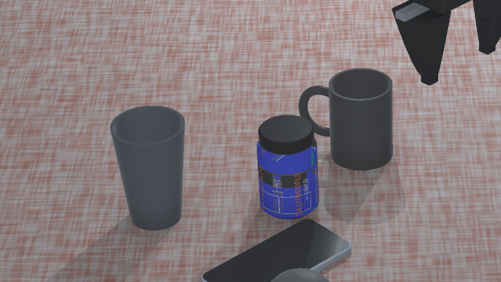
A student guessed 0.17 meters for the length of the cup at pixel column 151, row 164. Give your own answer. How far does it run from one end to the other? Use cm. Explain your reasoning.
Distance from the camera ~ 175.3 cm
Edges: (147, 106), (147, 230)
Size in pixels = 230 - 106 = 124 px
Focal length ~ 1730 px
True size = distance from the camera * size in pixels / focal length = 175.3 * 124 / 1730 = 12.6 cm
